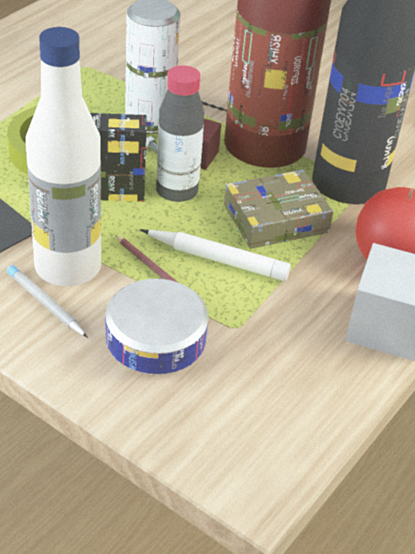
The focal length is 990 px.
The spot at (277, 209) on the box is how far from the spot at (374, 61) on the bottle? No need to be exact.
A straight line from the spot at (374, 61) on the bottle to the spot at (277, 209) on the box would be 16 cm long.
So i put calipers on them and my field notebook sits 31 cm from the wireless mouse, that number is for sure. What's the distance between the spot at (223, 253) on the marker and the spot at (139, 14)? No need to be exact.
Going straight from the spot at (223, 253) on the marker to the spot at (139, 14) covers 26 cm.
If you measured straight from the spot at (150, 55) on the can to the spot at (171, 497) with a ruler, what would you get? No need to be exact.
The straight-line distance between the spot at (150, 55) on the can and the spot at (171, 497) is 46 cm.
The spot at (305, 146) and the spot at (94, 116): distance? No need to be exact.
The vector from the spot at (305, 146) to the spot at (94, 116) has a length of 24 cm.
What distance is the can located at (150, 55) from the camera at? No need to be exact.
The distance from the camera to the can located at (150, 55) is 99 cm.
